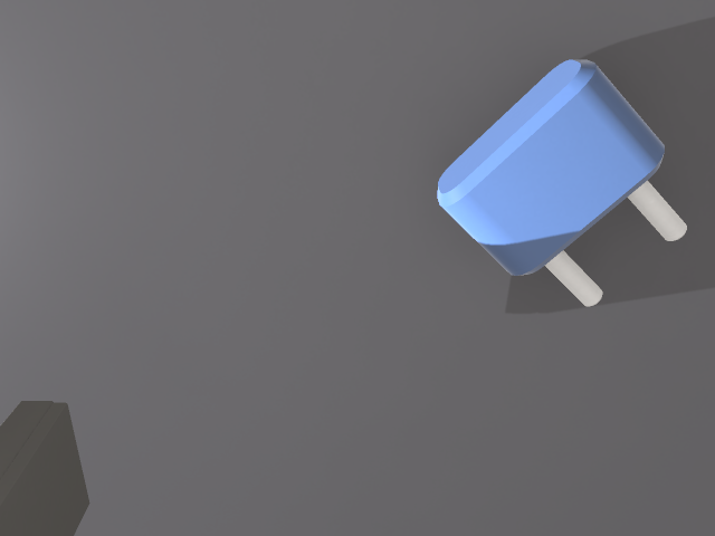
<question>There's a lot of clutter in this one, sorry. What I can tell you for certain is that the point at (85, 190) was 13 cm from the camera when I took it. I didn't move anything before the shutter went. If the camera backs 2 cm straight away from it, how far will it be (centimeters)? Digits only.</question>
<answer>15</answer>
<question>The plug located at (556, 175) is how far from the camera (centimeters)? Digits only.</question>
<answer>11</answer>
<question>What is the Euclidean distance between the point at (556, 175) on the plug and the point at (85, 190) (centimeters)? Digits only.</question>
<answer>9</answer>
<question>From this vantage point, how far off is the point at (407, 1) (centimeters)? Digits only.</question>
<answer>12</answer>
